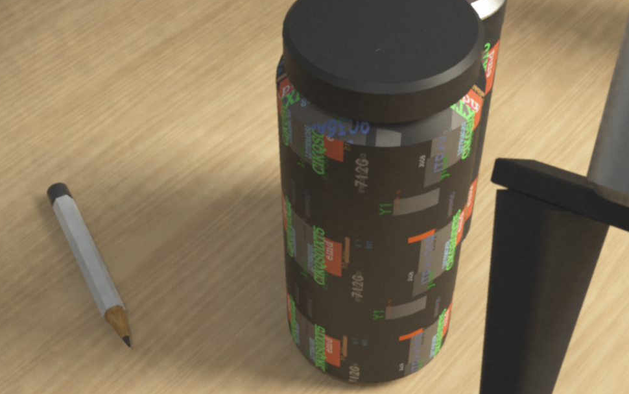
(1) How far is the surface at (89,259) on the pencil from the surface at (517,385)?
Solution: 25.1 centimetres
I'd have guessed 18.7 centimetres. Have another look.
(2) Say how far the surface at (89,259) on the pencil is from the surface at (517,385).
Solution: 25.1 centimetres
